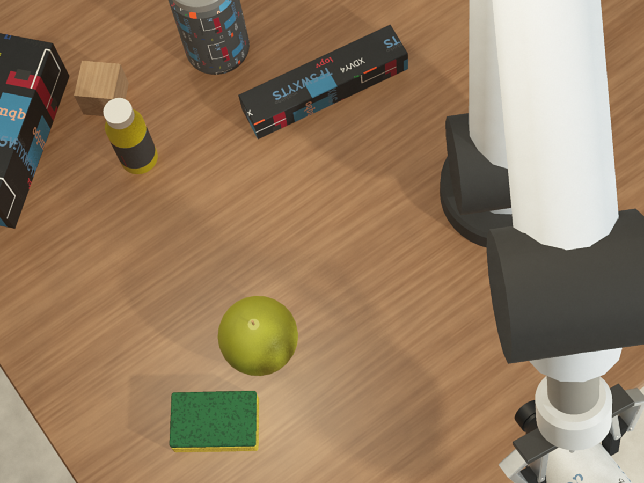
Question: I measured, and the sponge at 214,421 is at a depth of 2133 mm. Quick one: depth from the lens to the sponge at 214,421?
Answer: 2133 mm

